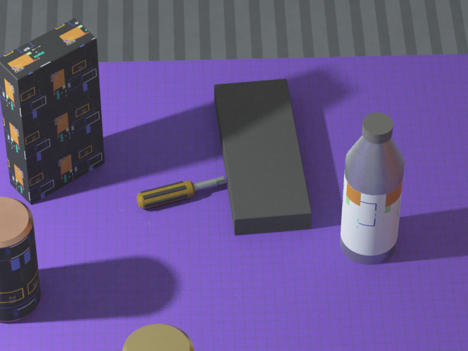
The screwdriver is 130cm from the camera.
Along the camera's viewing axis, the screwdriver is 130cm out.
